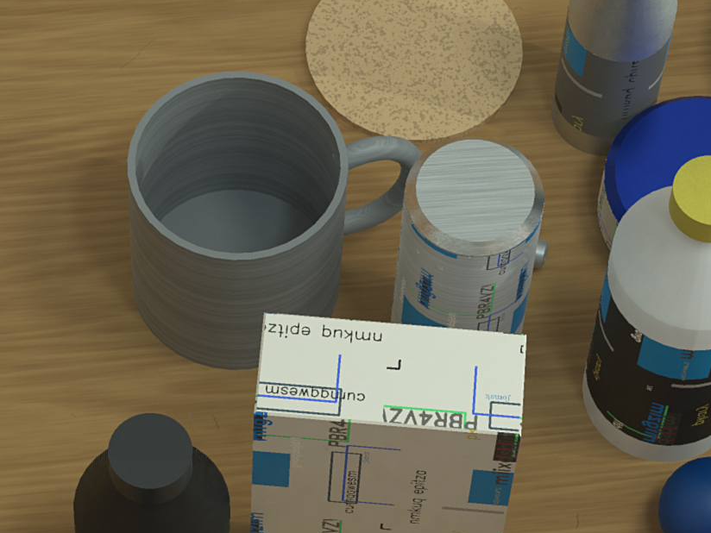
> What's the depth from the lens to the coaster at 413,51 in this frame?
Roughly 143.2 centimeters.
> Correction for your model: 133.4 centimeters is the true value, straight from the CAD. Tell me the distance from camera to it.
133.4 centimeters.
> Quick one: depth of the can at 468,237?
Roughly 115.2 centimeters.
